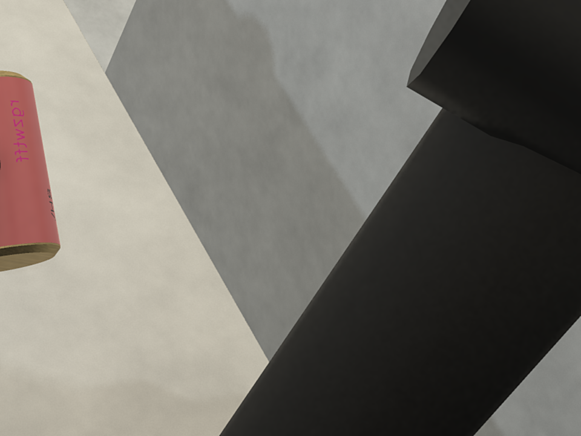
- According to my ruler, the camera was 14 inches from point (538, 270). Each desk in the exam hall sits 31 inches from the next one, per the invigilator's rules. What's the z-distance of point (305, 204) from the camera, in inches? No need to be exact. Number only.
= 49
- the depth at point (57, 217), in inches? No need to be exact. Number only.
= 33
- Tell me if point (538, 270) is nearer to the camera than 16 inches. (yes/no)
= yes
